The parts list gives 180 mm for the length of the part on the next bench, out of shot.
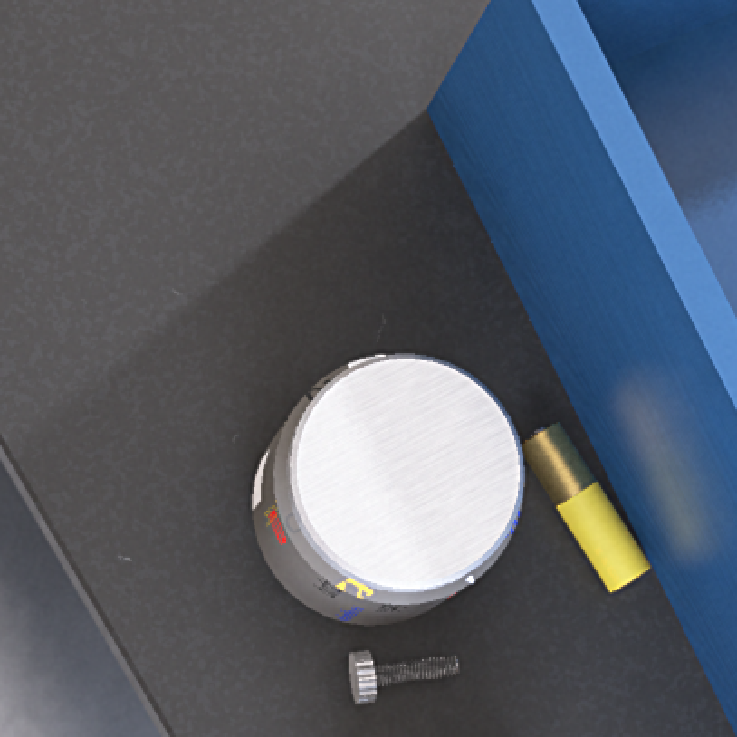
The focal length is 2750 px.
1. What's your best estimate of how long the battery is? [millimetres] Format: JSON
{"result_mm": 66}
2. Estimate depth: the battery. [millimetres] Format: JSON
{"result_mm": 1028}
